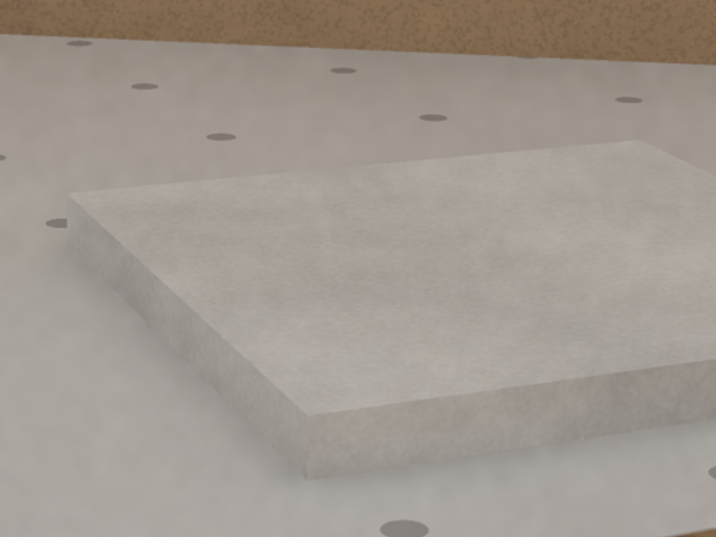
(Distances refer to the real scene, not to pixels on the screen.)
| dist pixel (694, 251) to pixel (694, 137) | 96mm |
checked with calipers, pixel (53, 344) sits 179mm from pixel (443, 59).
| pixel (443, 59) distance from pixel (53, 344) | 179mm |
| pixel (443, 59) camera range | 457mm |
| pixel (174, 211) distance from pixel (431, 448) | 80mm |
